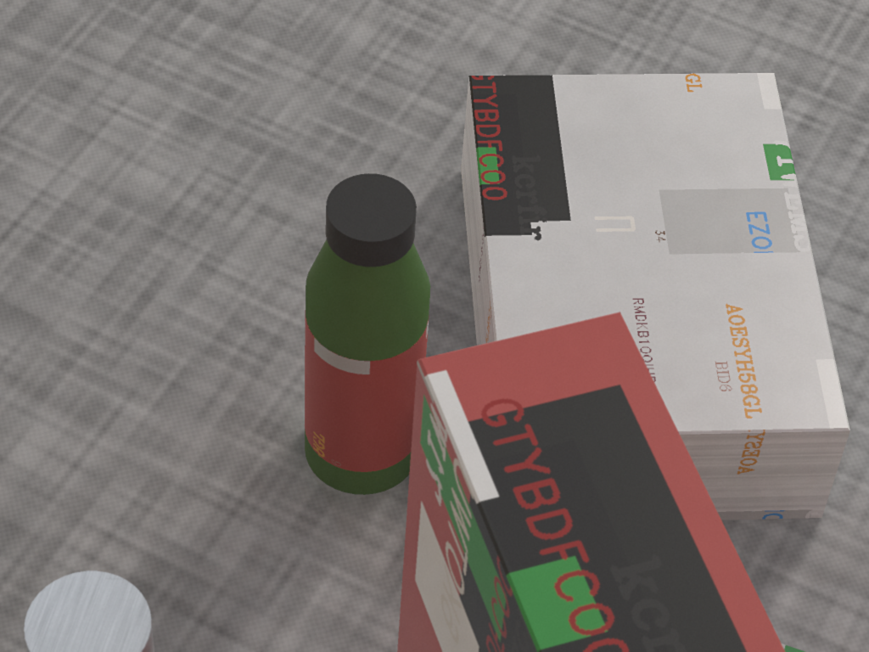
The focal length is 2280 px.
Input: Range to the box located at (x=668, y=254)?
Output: 85.2 centimetres
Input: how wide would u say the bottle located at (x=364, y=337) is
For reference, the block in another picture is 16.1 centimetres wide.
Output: 4.2 centimetres
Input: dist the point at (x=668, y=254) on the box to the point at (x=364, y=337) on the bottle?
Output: 14 centimetres
